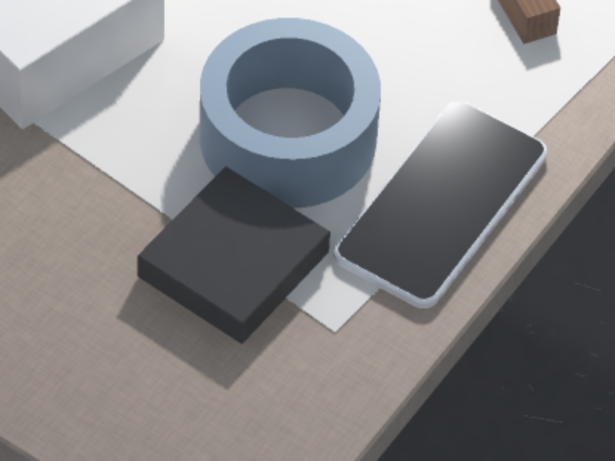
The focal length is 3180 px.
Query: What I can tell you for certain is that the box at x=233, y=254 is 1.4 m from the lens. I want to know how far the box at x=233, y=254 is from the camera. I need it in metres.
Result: 1.4 m.
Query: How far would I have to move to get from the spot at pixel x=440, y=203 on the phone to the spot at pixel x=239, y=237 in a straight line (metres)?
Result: Roughly 0.1 m.
